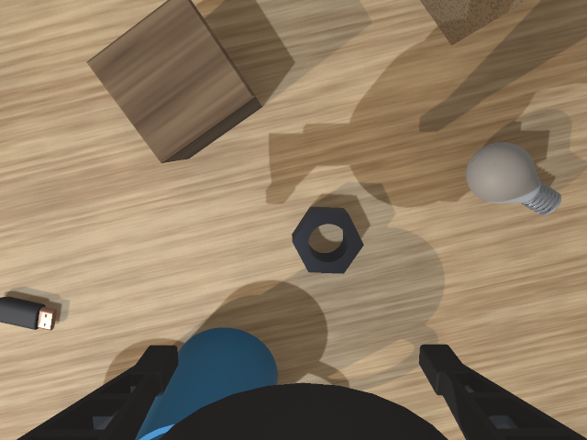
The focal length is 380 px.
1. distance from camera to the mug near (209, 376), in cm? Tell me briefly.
21.2 cm from the camera.
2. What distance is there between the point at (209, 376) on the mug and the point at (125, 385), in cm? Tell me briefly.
Approximately 9 cm.
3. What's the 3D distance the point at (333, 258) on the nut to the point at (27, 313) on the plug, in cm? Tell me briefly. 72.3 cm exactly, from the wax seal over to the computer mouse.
It comes to 20.5 cm.
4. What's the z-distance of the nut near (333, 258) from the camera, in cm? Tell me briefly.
Its depth is about 24.5 cm.
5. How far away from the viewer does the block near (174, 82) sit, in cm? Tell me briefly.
Looks like 18.1 cm.
